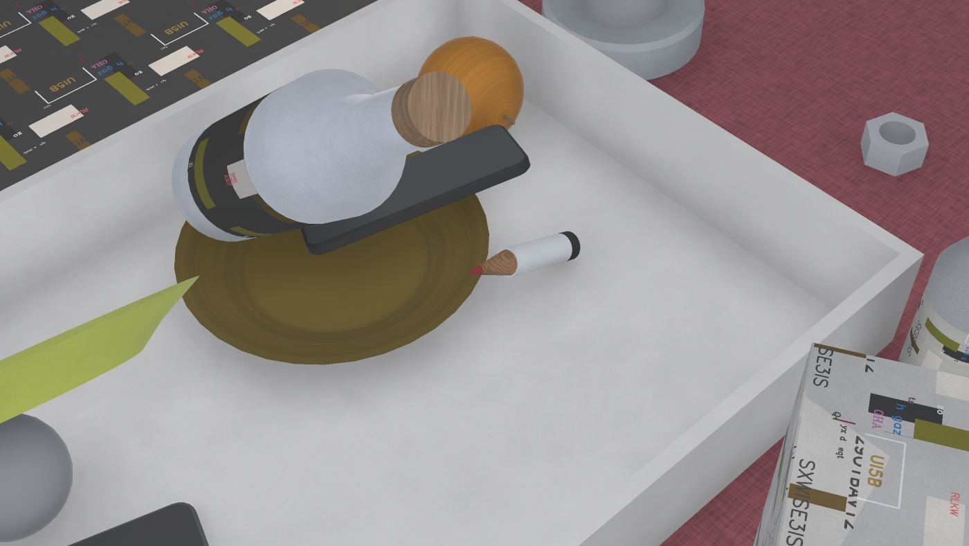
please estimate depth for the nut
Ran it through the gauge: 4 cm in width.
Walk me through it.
Real size ≈ 4.0 cm, as given
Endpoints: (863, 133), (925, 155)
Size in pixels = sqrt((925 - 863)^2 + (155 - 133)^2) = 66 px
Focal length ≈ 1180 px
Depth = focal length * real size / size in pixels = 1180 * 4.0 / 66 = 71.5 cm
